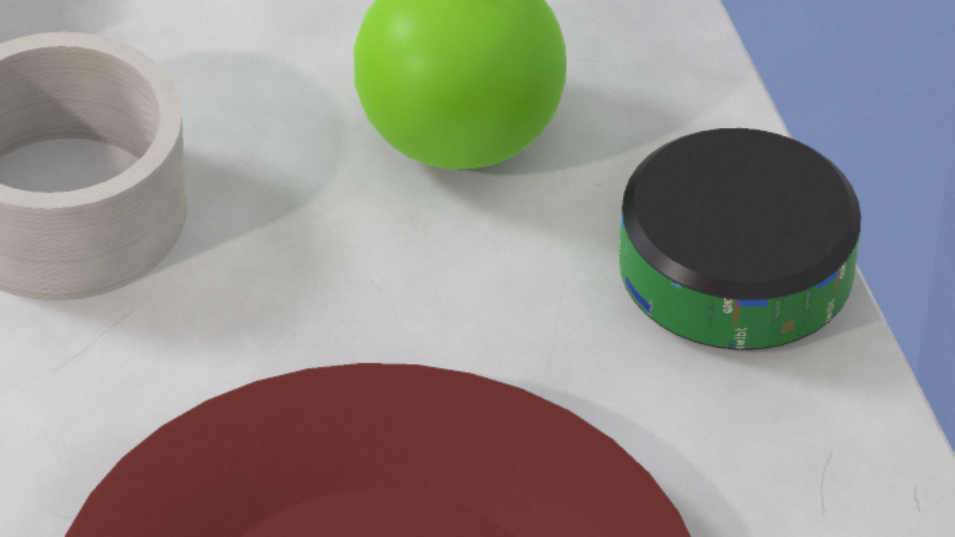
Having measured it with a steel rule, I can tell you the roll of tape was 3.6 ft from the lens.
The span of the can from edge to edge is 0.2 ft.
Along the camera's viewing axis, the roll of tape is 3.6 ft out.
